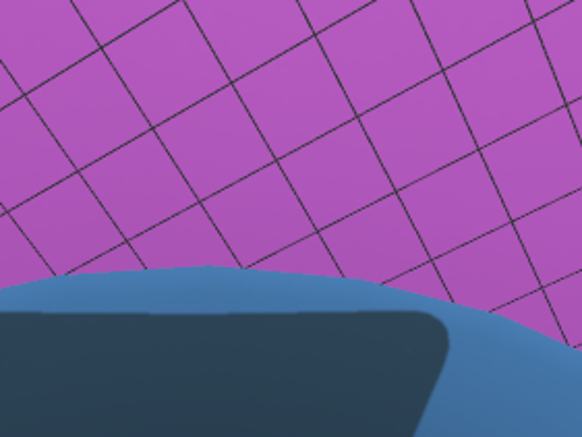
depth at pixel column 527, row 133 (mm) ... 104
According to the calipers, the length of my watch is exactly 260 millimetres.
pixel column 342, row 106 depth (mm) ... 102
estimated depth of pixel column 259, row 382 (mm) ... 101
